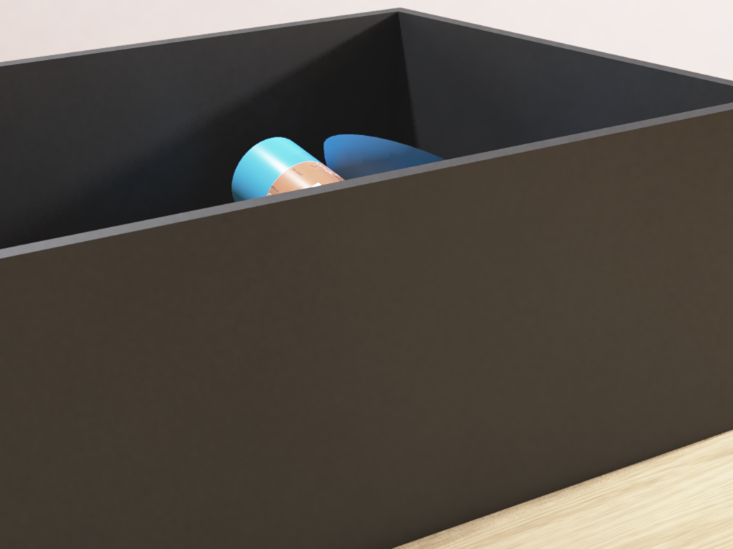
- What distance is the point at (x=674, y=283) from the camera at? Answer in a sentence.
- The range from the camera to the point at (x=674, y=283) is 125.3 centimetres.
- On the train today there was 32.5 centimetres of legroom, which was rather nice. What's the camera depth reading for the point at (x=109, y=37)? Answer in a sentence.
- The distance from the camera to the point at (x=109, y=37) is 480.3 centimetres.
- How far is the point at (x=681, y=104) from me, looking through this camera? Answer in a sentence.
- Measured from the camera, the point at (x=681, y=104) is 135.2 centimetres away.
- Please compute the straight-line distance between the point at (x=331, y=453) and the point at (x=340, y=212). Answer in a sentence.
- From the point at (x=331, y=453) to the point at (x=340, y=212) it is 13.7 centimetres.
